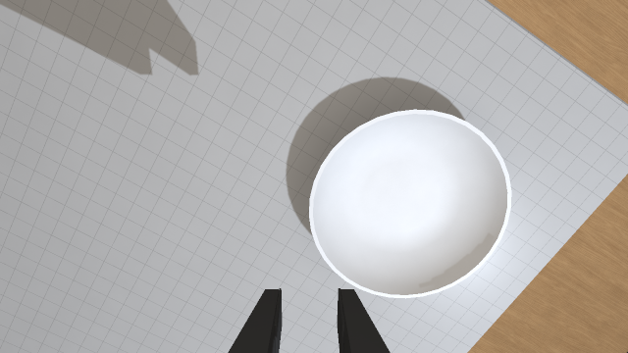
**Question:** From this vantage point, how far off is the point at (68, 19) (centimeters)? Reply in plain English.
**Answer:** The point at (68, 19) sits about 26.9 centimeters away.

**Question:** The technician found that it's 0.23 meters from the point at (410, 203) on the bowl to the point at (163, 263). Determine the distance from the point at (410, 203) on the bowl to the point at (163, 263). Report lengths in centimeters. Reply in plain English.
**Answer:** 23 centimeters, as you mentioned.

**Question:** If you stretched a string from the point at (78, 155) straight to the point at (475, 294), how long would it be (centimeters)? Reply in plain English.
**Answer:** It comes to 37.6 centimeters.

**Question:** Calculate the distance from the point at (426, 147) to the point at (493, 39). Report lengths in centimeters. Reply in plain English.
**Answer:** I get 9.6 centimeters.

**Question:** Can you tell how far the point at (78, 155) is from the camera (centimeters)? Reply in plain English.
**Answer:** The depth is 30.8 centimeters.

